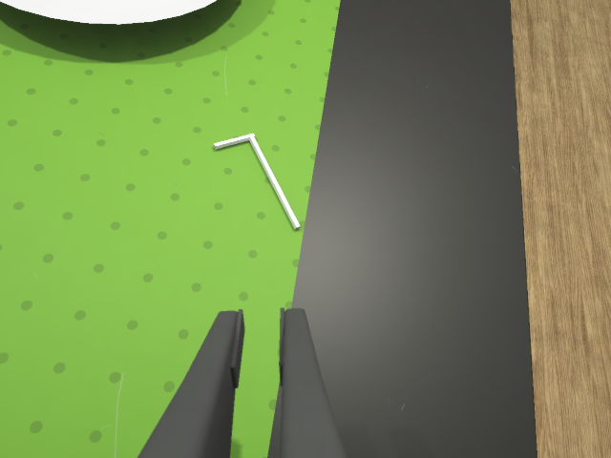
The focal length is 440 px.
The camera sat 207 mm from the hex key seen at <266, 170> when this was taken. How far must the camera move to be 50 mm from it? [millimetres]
157 mm

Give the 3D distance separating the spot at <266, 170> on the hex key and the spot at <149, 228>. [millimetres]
59 mm

